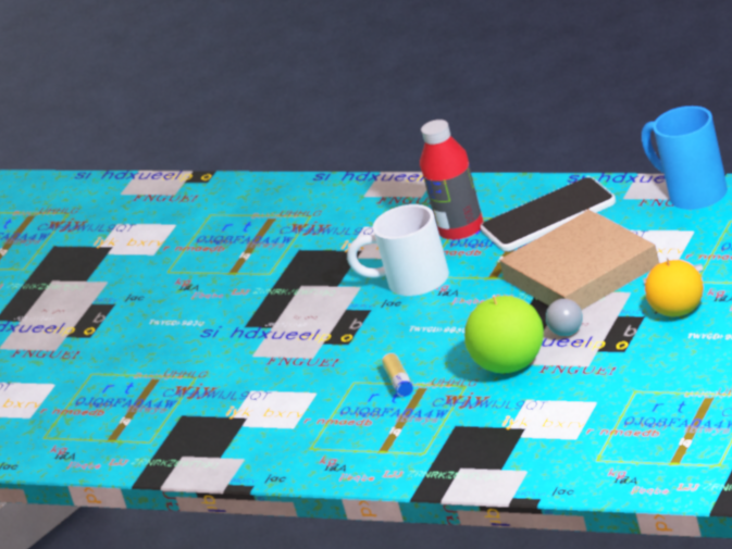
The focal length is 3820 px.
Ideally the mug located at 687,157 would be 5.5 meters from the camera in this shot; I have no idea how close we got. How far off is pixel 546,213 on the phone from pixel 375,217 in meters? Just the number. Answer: 0.2
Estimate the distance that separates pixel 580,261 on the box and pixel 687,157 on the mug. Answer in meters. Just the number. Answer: 0.2
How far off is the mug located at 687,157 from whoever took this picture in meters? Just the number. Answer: 4.2
